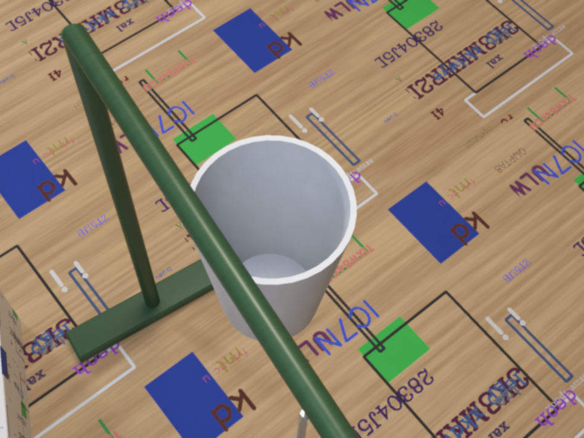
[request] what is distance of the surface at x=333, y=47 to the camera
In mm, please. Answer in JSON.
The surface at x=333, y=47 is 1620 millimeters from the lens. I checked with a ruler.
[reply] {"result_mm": 1620}
